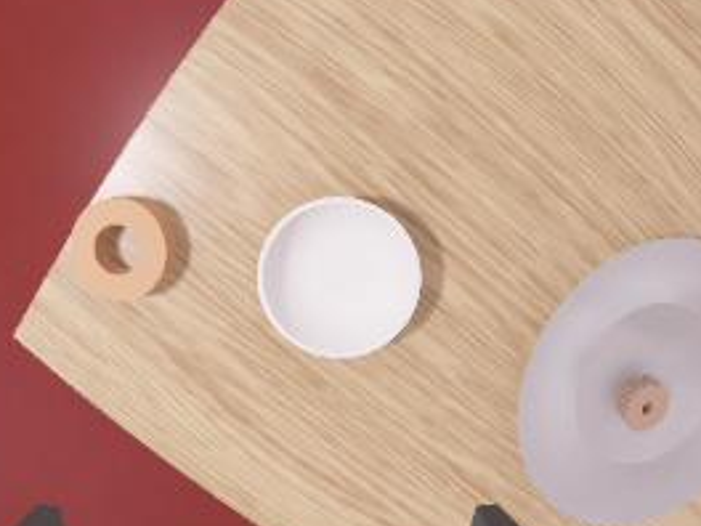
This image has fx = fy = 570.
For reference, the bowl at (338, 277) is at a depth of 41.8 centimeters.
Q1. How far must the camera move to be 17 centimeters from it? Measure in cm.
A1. 24.8 centimeters

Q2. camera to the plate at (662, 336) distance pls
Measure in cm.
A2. 42.3 centimeters

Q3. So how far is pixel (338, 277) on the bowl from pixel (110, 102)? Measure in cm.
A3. 131.9 centimeters

